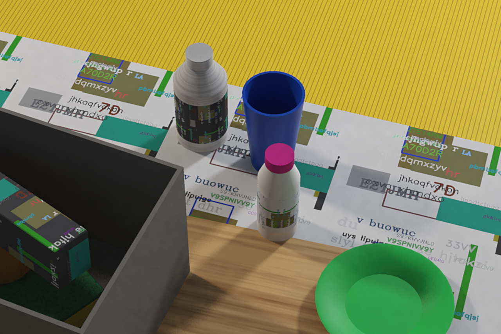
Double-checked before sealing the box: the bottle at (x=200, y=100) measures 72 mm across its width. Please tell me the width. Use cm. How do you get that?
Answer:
True size ≈ 7.2 cm (from the question)
There's nothing to calculate: the width is 7.2 cm.
